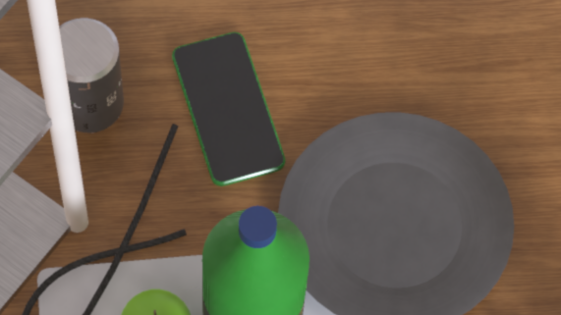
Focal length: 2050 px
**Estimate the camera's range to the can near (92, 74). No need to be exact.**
about 6 ft

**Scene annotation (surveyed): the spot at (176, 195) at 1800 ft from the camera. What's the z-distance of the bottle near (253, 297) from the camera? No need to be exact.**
about 5 ft

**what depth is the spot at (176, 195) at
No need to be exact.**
Roughly 6 ft. The 1800 ft figure must have the wrong number or unit.

